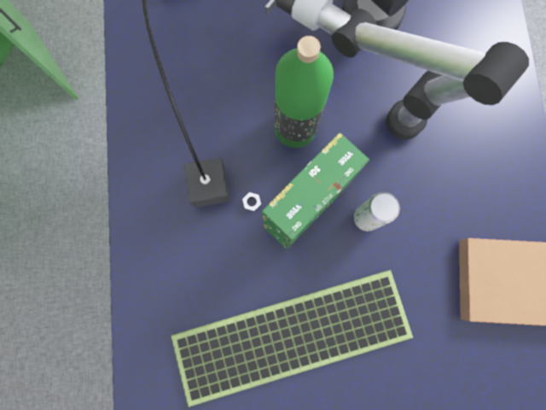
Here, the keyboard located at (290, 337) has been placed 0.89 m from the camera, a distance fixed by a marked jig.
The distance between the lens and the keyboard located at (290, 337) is 0.89 m.
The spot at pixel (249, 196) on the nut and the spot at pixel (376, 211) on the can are 0.285 m apart.
